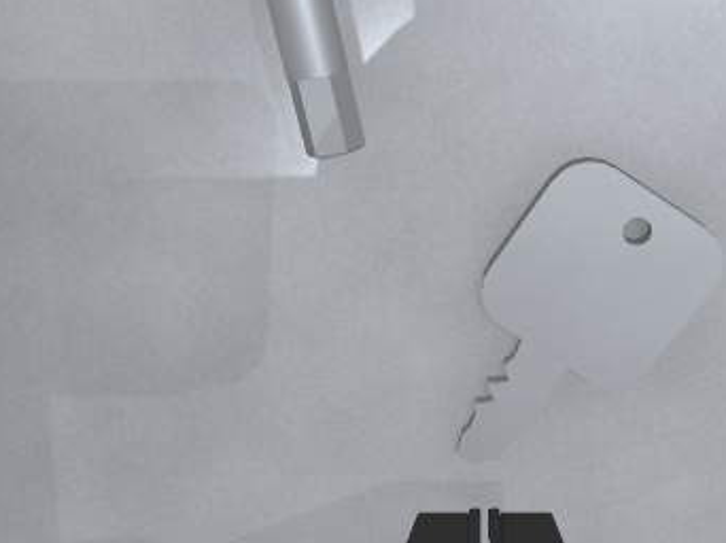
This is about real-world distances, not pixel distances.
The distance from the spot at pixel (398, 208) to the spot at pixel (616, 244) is 3 centimetres.
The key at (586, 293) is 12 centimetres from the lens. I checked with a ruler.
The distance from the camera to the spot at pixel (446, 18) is 11.2 centimetres.
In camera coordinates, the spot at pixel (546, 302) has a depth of 12.1 centimetres.
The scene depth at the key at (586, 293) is 12 centimetres.
